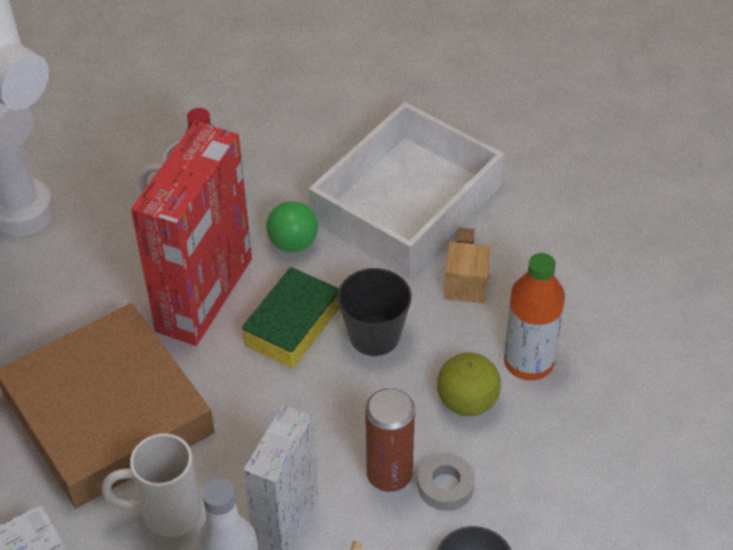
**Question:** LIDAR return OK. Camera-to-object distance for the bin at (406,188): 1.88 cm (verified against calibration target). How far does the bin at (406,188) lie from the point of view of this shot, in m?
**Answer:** 1.88 cm can't be right. It looks like about 1.88 m.

